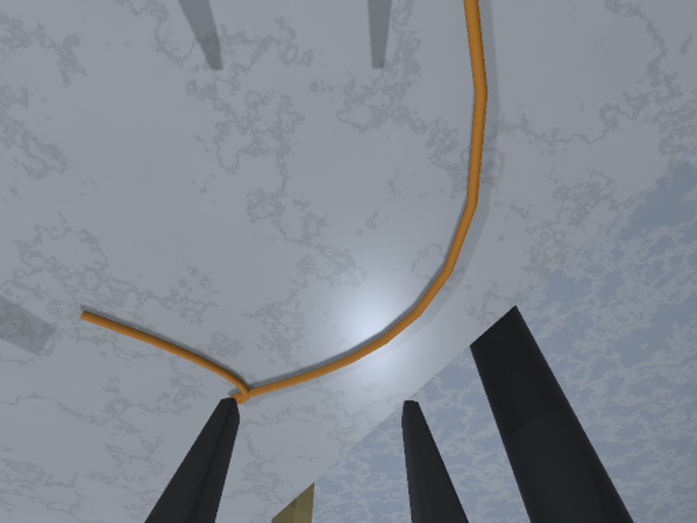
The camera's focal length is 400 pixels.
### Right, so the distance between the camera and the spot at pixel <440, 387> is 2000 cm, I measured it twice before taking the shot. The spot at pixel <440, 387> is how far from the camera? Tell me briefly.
2000 cm can't be right. It looks like about 119.9 cm.

